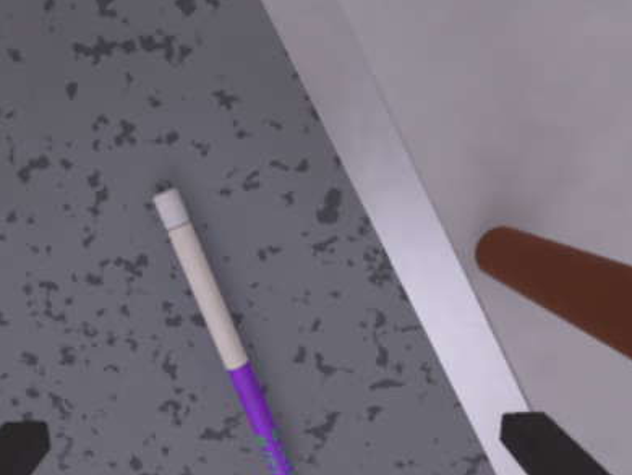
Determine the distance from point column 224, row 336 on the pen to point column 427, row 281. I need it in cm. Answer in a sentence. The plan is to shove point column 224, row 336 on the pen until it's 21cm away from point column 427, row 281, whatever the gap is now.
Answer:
The Euclidean distance from point column 224, row 336 on the pen to point column 427, row 281 measures 8.5cm.
